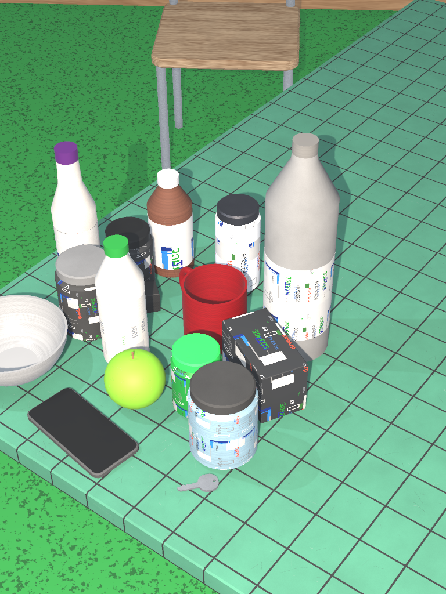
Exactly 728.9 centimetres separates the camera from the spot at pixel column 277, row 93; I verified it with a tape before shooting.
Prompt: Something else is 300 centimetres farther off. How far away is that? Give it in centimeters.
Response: 1028.9 centimetres

